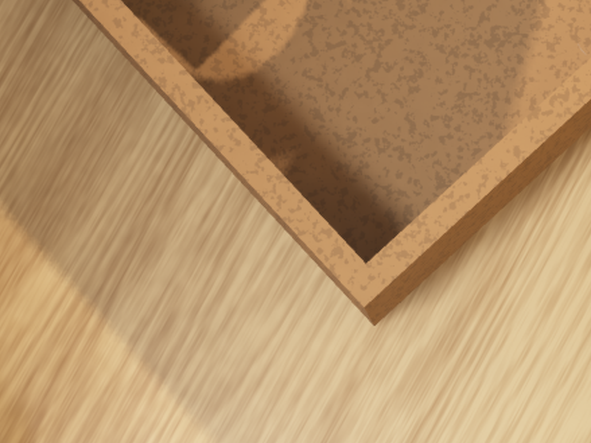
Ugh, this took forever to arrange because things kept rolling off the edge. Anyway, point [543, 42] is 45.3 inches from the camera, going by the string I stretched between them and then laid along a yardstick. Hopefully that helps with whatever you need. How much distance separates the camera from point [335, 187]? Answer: approx. 45.2 inches
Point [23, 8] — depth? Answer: approx. 46.3 inches
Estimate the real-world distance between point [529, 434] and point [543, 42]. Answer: approx. 6.7 inches
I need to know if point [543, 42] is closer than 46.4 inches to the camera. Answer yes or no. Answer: yes
